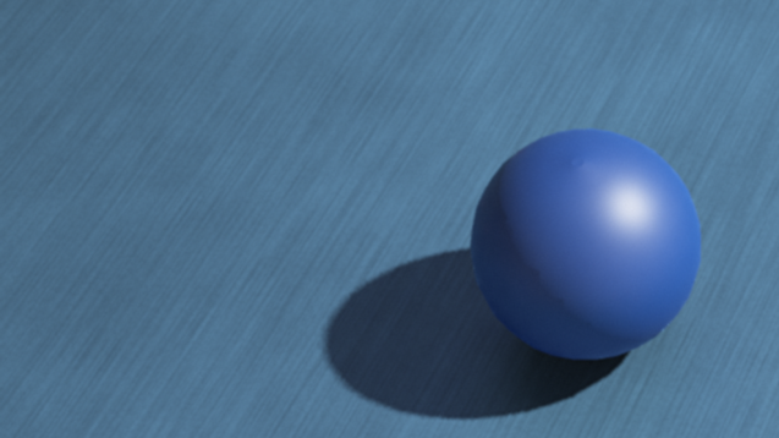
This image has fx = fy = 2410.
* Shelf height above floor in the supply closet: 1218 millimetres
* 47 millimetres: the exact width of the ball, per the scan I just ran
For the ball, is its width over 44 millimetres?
Yes

